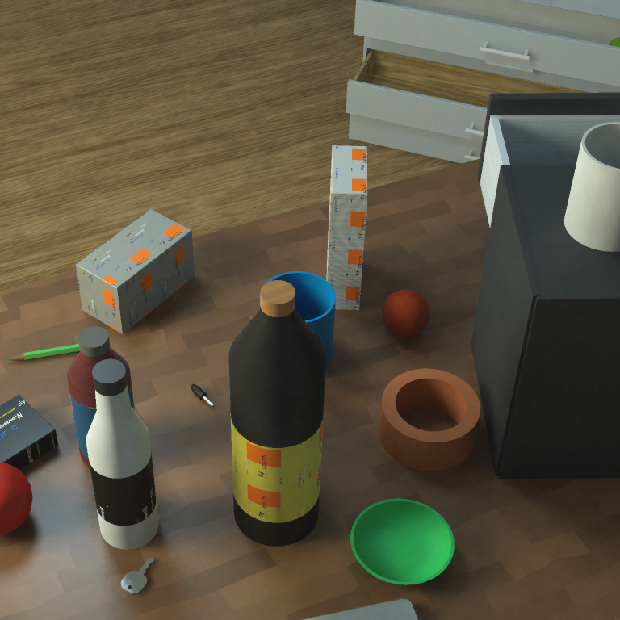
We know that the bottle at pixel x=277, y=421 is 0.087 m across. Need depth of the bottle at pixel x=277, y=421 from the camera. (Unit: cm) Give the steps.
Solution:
True span ≈ 8.7 cm (as stated)
Opposite edges: (231, 413), (323, 413)
Span in the image = 323 - 231 = 92 px
Focal length ≈ 1200 px
Distance from the camera = focal length * true span / span in the image = 1200 * 8.7 / 92 = 113.5 cm
